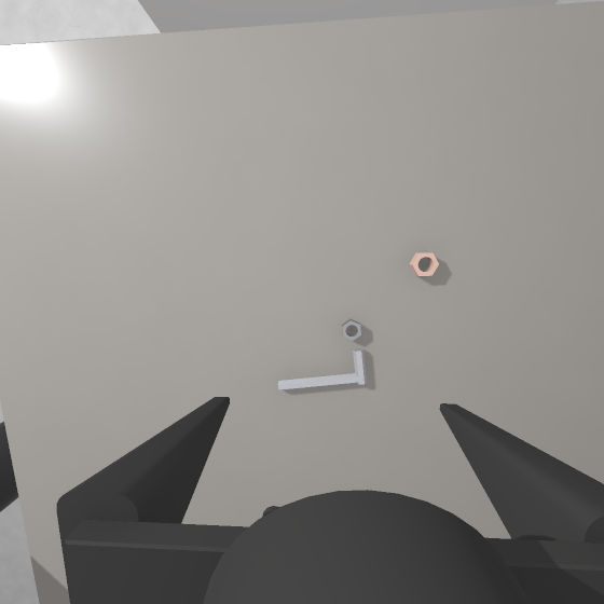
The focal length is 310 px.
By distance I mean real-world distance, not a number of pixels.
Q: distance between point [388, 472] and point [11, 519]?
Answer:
187.2 cm
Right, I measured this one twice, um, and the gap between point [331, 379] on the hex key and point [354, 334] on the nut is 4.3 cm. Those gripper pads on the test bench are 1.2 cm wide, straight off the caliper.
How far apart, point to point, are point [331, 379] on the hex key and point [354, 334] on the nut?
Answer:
4.3 cm
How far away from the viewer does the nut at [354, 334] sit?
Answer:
26.6 cm
